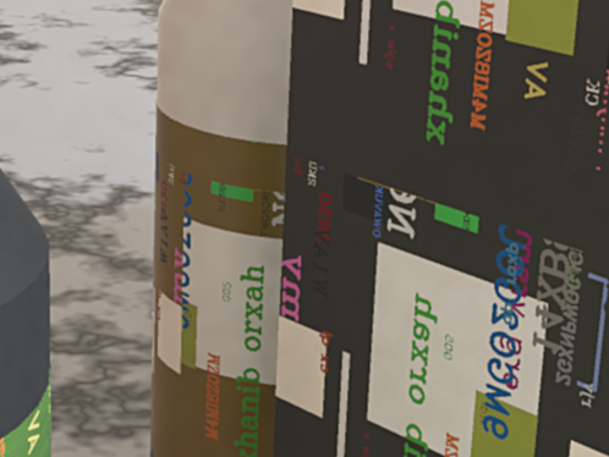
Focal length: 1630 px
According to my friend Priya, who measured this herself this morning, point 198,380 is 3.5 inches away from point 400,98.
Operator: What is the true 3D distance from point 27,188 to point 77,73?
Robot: I get 6.8 inches.
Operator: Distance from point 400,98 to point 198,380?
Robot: I get 3.5 inches.
